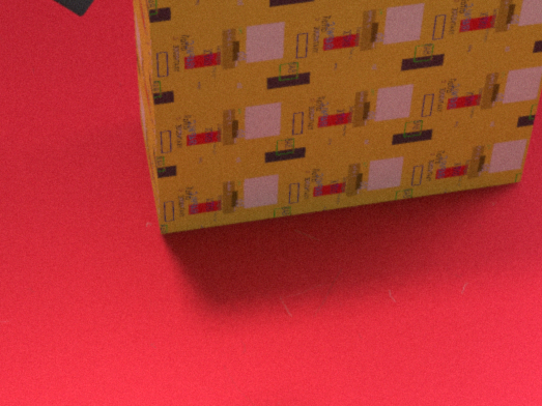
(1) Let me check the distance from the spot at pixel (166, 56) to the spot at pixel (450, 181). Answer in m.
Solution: 0.169
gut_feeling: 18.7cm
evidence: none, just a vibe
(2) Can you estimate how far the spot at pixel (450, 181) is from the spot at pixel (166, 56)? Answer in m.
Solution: 0.169
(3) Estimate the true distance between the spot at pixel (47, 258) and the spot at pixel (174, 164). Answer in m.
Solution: 0.078
